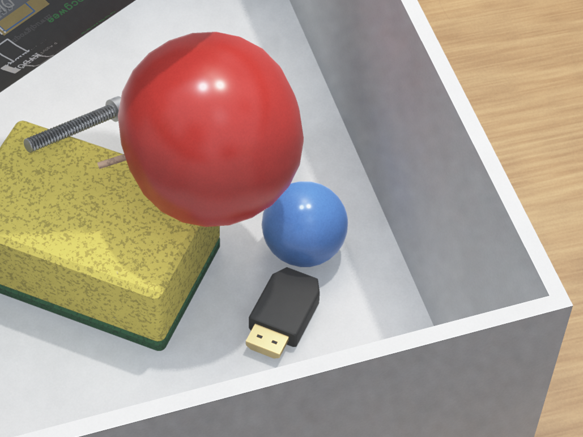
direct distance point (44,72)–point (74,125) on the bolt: 82 millimetres
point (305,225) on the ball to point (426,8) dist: 161 millimetres
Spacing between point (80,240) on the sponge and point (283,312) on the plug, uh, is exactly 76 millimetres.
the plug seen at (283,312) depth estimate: 561 millimetres
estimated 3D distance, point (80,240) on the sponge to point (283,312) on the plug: 76 millimetres
